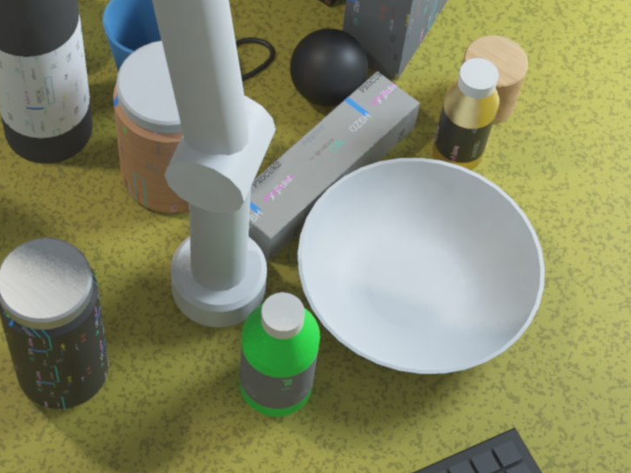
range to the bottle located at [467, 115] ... 113 centimetres
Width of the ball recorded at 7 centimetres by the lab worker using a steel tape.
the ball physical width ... 7 centimetres
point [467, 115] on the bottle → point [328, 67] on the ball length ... 14 centimetres
